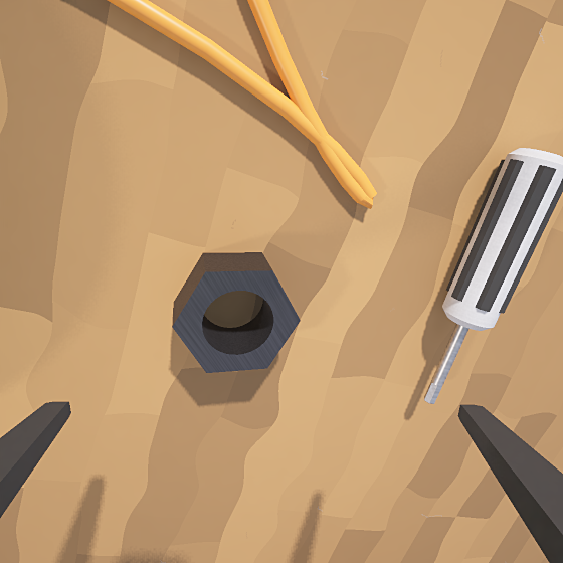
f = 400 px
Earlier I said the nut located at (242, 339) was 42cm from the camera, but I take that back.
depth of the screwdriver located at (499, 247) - 15cm
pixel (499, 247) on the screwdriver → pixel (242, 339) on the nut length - 10cm
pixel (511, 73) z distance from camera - 15cm
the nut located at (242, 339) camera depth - 15cm
